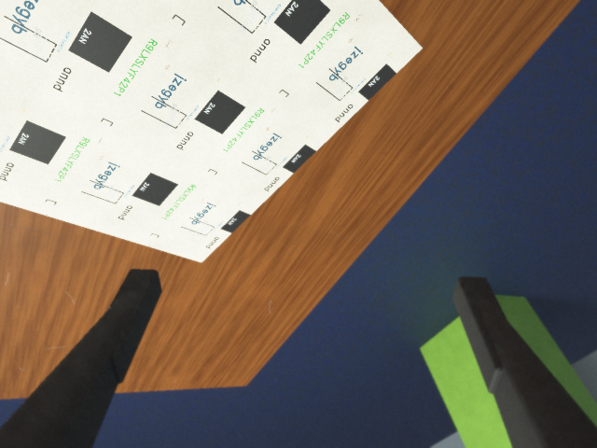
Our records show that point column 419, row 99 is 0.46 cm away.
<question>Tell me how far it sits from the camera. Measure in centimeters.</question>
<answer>I think there's been a mix-up: it looks like 27.4 cm, not 0.46 cm.</answer>
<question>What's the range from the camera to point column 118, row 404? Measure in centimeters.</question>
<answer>233.1 cm</answer>
